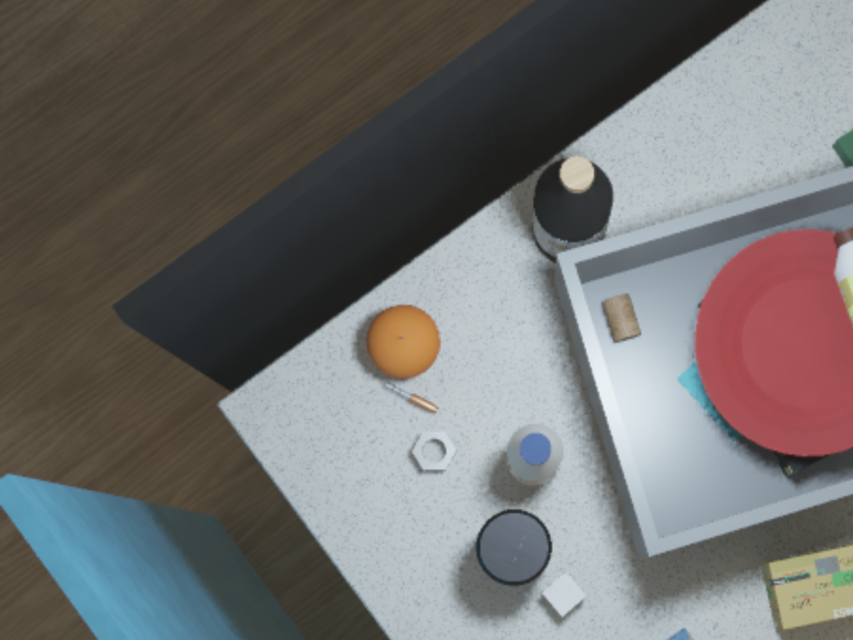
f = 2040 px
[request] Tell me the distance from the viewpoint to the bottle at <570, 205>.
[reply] Approx. 1.89 m
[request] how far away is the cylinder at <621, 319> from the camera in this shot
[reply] Approx. 2.08 m
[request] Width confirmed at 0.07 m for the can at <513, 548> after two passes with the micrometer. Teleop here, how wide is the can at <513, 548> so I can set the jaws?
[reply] 0.07 m
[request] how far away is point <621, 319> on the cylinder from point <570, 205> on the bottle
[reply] Approx. 0.22 m
